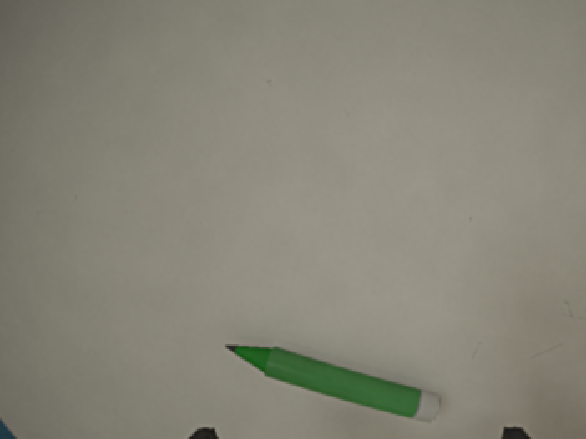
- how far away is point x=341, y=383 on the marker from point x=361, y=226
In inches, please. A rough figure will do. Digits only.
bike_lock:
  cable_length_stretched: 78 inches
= 3
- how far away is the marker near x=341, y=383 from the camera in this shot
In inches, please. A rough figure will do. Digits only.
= 7
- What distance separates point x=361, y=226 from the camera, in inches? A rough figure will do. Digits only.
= 7
